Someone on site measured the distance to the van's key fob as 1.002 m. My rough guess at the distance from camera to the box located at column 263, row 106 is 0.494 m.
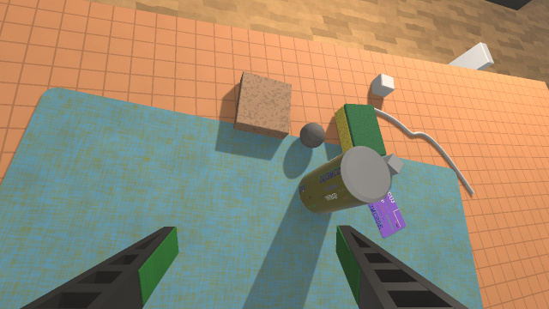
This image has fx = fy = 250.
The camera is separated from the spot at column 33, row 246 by 0.264 m.
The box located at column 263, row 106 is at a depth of 0.379 m.
